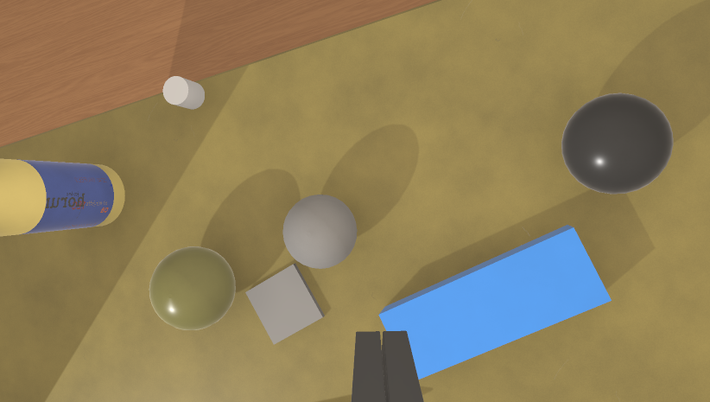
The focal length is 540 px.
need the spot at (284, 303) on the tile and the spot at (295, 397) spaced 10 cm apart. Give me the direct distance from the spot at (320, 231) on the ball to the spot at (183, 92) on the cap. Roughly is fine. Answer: Around 17 cm, point to point.
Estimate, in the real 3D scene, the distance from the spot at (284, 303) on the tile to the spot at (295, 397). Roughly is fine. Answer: The distance is about 8 cm.
